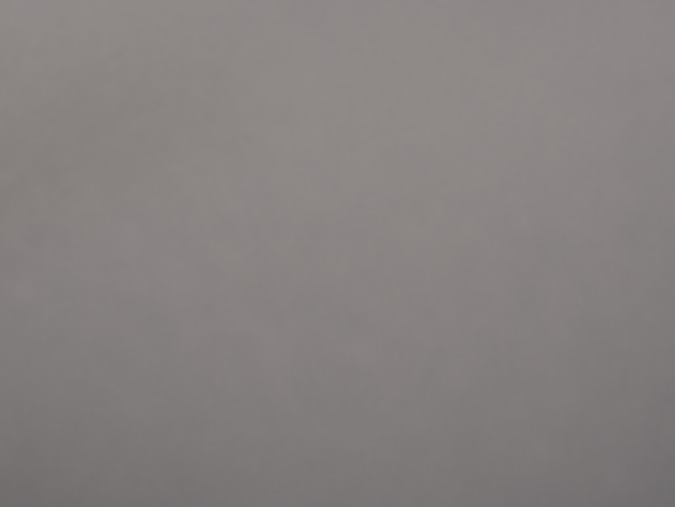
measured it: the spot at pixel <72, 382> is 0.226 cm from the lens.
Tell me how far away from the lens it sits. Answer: That 0.226 cm doesn't fit this picture. I'd estimate 0.226 metres.
